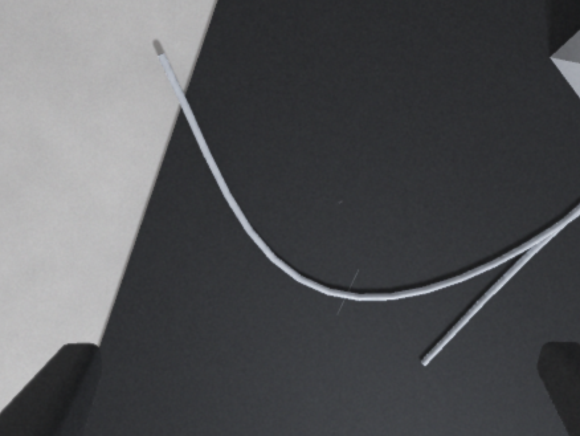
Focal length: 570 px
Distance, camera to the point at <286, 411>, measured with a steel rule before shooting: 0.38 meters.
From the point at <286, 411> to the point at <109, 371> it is 0.118 meters.
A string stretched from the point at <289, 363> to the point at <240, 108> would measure 0.168 meters.
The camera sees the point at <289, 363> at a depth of 0.366 meters.
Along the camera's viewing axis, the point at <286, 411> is 0.38 meters out.
